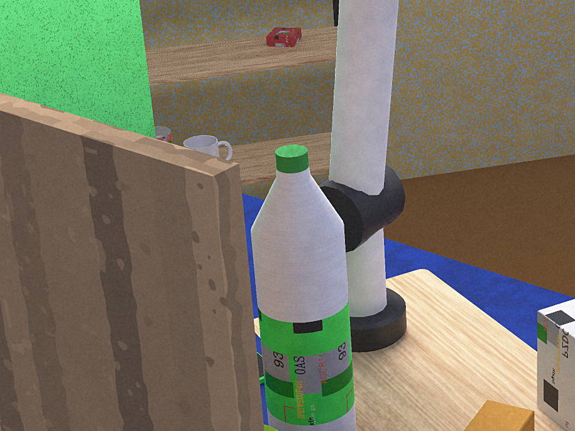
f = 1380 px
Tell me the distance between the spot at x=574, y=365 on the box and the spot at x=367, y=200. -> 0.29 meters
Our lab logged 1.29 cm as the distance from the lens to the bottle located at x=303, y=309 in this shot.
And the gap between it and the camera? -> It looks closer to 1.29 meters, so I'd double-check that 1.29 cm.
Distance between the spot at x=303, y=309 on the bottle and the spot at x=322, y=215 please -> 0.09 meters
